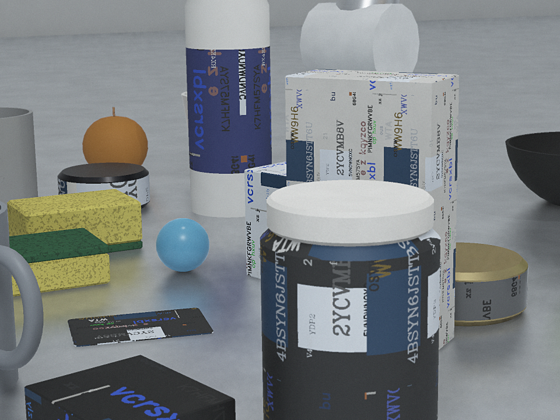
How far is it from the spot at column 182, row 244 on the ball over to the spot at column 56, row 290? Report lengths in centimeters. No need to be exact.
10

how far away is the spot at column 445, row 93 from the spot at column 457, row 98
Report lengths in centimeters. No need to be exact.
2

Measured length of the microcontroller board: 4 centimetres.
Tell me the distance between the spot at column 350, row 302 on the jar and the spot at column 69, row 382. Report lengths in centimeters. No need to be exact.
16

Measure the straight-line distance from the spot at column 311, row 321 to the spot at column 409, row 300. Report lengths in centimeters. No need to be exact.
4

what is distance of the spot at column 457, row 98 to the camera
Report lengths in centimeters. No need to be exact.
66

